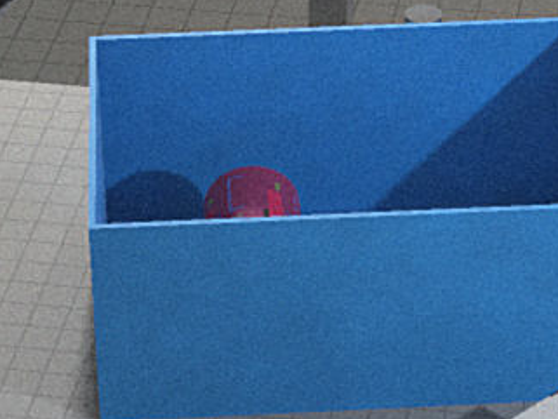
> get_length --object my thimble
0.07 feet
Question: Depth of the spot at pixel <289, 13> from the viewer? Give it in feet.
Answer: 13.9 feet

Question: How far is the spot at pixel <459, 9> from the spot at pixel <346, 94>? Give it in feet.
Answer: 6.6 feet

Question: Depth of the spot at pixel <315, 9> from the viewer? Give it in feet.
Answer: 13.3 feet

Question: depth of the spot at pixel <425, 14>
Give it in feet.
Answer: 7.6 feet

